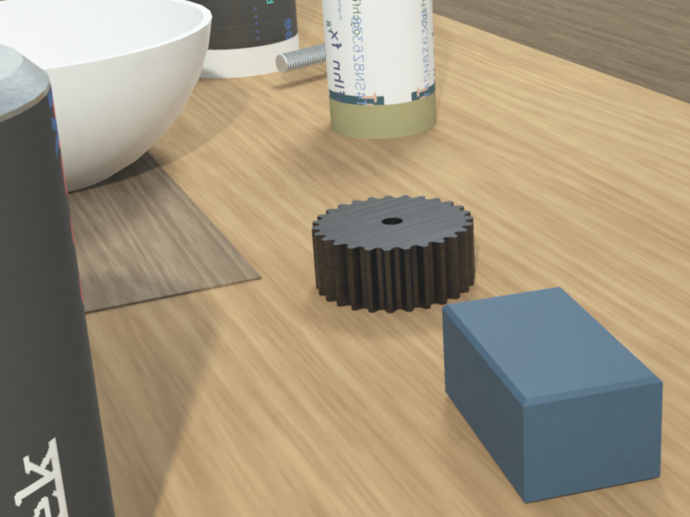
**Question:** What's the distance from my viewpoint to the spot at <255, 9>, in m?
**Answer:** 0.675 meters

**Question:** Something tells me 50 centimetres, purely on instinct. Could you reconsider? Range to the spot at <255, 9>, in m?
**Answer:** 0.675 meters

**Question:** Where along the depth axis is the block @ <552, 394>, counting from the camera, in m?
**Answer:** 0.279 meters

